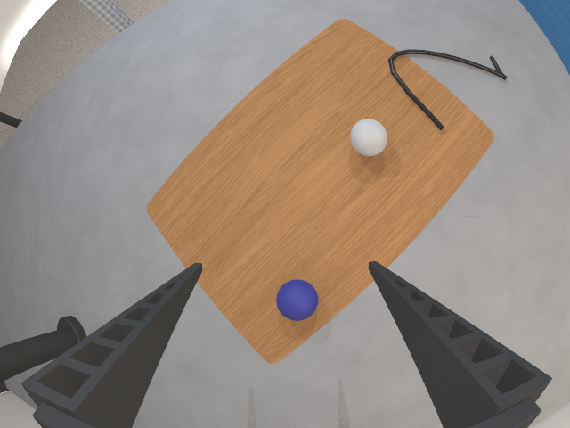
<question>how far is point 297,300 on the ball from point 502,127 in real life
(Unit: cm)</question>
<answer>The Euclidean distance from point 297,300 on the ball to point 502,127 measures 33 cm.</answer>
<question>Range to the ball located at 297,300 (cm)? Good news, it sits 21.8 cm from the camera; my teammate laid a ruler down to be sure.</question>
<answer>Measured from the camera, the ball located at 297,300 is 21.8 cm away.</answer>
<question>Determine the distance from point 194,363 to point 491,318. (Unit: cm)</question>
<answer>Between point 194,363 and point 491,318, the distance is 34.6 cm.</answer>
